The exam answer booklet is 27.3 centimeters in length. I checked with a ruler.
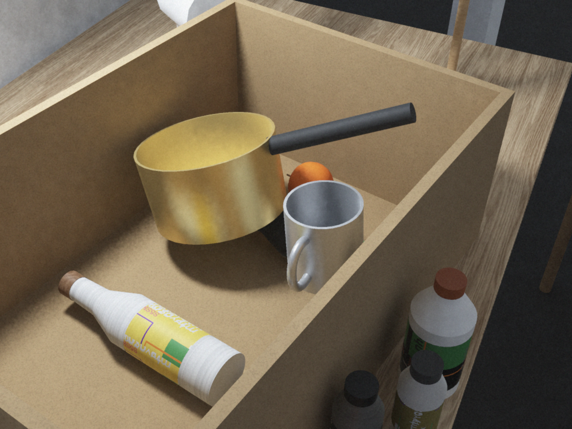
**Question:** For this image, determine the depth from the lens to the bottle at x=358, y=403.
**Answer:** About 63.6 centimeters from the camera.

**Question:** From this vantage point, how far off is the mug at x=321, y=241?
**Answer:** Close to 74.9 centimeters.

